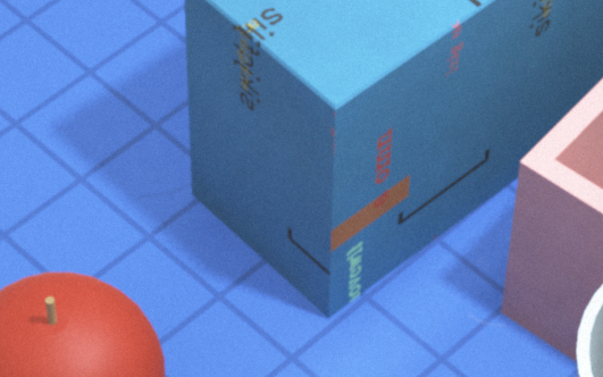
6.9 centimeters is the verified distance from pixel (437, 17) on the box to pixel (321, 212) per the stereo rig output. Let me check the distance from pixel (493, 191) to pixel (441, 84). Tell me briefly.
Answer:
Straight line: 8.2 centimeters.
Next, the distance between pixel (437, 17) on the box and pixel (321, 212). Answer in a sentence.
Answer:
No need to estimate: it's 6.9 centimeters.
